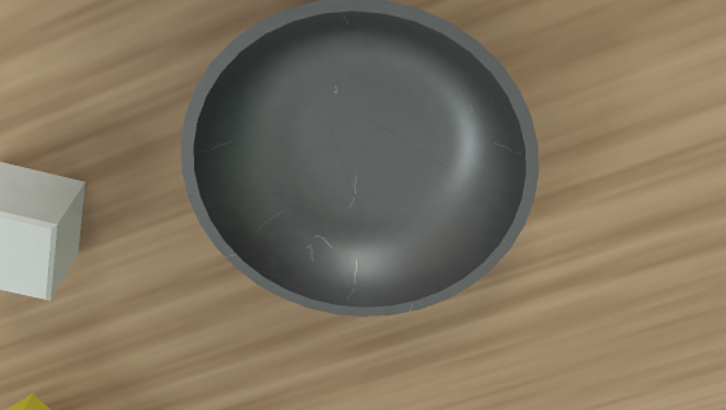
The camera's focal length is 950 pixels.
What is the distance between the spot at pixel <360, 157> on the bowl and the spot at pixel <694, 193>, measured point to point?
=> 3.5 in
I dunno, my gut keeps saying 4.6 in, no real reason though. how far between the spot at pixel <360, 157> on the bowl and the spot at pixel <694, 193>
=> 3.5 in
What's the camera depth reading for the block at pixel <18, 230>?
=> 9.4 in
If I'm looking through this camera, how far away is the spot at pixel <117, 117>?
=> 9.7 in
